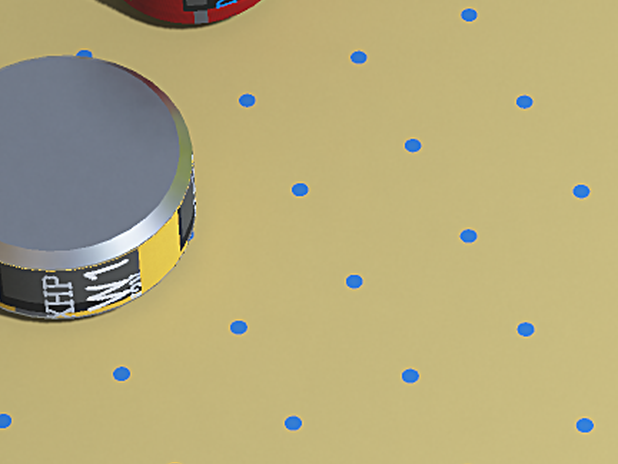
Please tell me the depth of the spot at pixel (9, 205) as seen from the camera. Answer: The camera sees the spot at pixel (9, 205) at a depth of 5 ft.
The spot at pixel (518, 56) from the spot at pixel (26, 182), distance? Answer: The 3D distance between the spot at pixel (518, 56) and the spot at pixel (26, 182) comes to 0.6 ft.
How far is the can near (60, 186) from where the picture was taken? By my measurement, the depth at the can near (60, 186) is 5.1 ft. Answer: Seen from the camera, the can near (60, 186) lies at a depth of 5.1 ft.
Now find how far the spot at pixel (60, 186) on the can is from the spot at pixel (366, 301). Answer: Straight-line distance, the spot at pixel (60, 186) on the can to the spot at pixel (366, 301): 0.3 ft.
